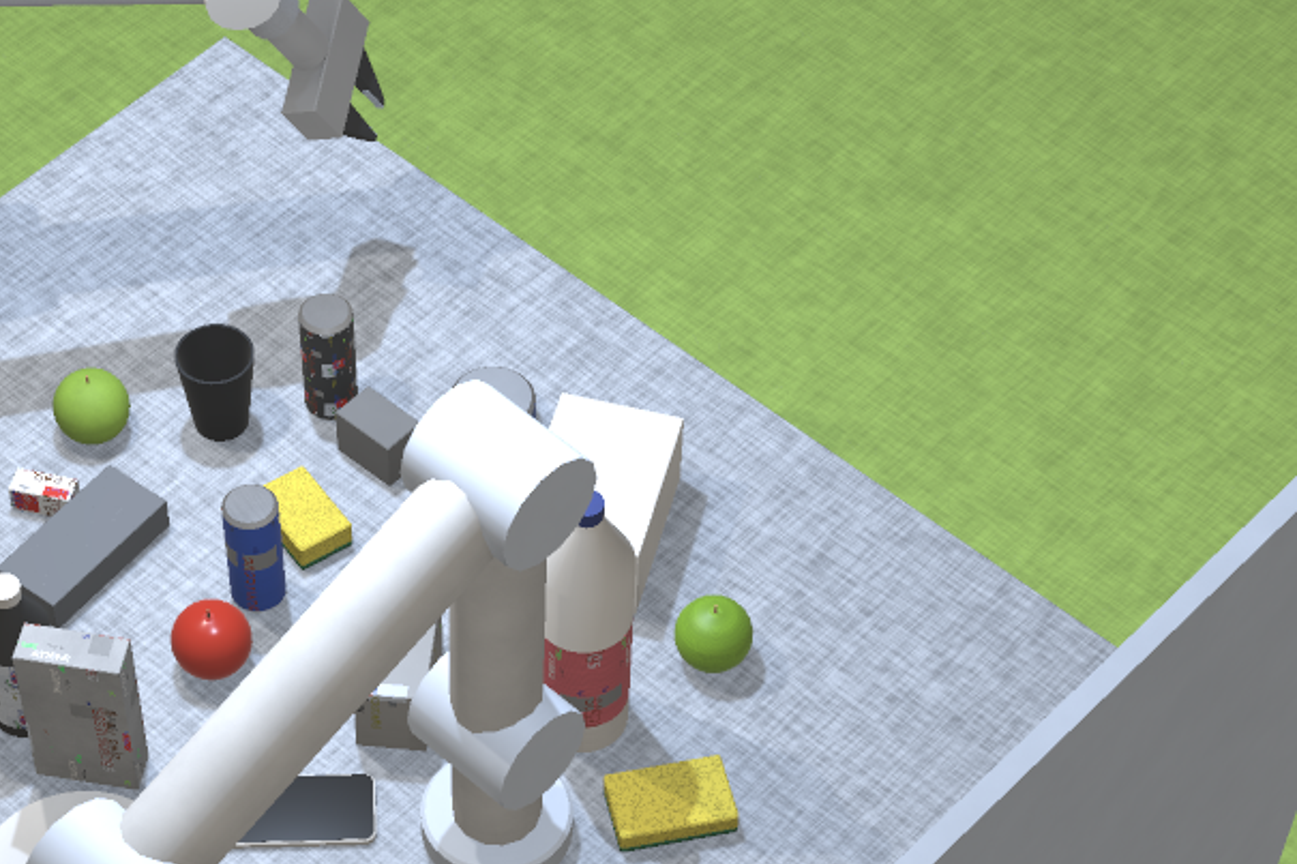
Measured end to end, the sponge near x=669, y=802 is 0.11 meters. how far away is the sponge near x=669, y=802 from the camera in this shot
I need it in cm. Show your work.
Physical size = 11.0 cm (as stated)
Edge pixels: (609, 814), (730, 792)
Apparent size = √((730 − 609)² + (814 − 792)²) = 123 px
Focal length ≈ 3350 px
Distance from the camera = focal length × physical size ÷ apparent size = 3350 × 11.0 ÷ 123 = 299.6 cm
